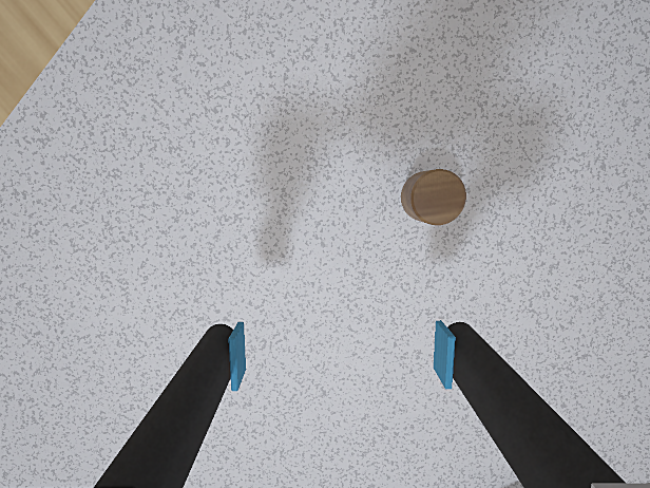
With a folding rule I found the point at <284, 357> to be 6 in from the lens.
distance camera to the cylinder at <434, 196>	5 in
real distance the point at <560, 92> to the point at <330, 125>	3.5 in
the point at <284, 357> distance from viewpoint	6 in
